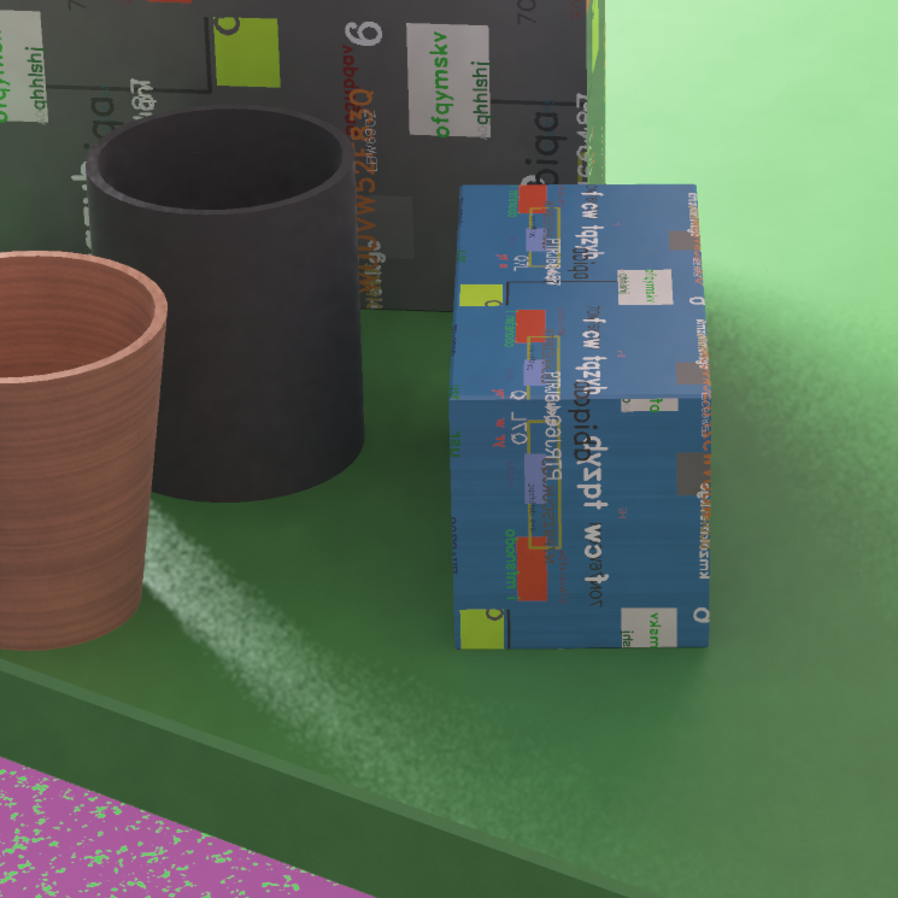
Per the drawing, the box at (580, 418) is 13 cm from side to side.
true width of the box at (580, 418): 13 cm
